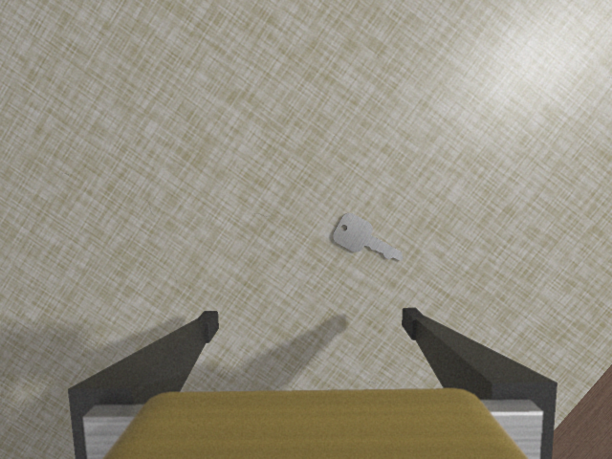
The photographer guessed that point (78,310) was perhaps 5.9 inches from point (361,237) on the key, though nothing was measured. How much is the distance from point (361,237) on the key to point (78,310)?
roughly 7.5 inches
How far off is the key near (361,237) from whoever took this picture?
roughly 8.1 inches
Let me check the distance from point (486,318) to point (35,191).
roughly 11.8 inches
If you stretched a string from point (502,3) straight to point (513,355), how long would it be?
roughly 8.6 inches
